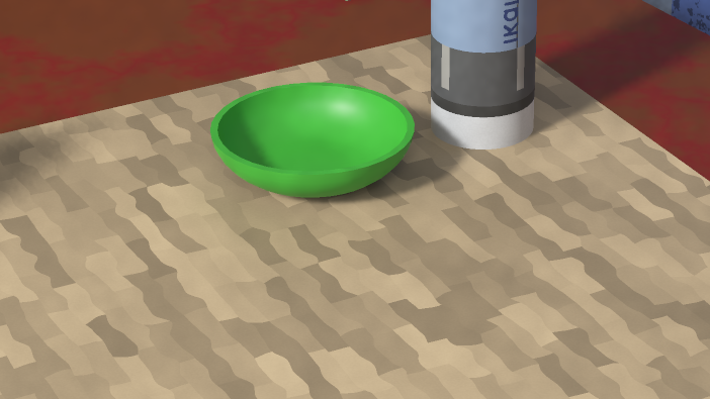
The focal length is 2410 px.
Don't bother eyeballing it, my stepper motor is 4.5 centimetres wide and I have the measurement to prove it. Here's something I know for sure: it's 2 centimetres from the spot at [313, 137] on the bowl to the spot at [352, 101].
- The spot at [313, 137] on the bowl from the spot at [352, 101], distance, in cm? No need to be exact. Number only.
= 2
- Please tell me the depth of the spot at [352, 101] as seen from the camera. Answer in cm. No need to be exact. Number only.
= 89
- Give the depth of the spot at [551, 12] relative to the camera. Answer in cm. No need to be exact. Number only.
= 100
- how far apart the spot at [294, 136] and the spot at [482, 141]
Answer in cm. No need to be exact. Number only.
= 7
